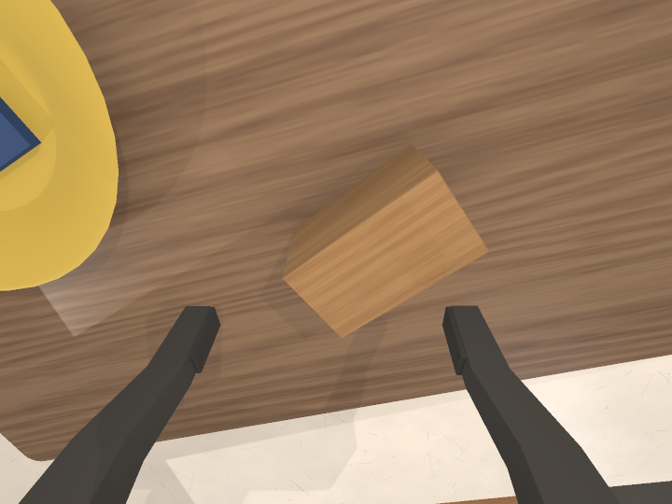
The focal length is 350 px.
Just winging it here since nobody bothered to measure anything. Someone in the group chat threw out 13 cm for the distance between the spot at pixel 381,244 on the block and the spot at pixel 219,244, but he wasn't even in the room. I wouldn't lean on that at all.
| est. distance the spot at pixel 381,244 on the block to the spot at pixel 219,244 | 9 cm |
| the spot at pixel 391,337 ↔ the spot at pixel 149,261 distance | 14 cm |
